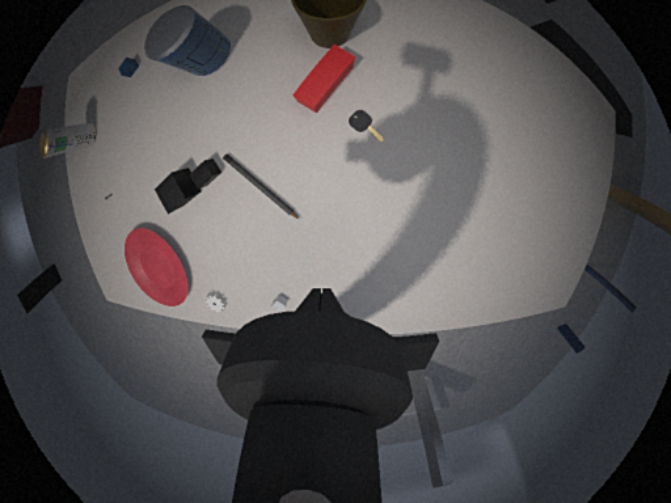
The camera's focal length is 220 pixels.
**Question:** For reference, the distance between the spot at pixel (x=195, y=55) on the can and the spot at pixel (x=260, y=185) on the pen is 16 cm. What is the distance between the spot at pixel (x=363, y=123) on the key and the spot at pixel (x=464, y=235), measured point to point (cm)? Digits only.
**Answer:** 19

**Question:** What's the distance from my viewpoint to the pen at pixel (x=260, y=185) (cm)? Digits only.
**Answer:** 22

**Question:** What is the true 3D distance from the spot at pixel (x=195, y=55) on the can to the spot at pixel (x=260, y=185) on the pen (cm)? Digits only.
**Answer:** 16

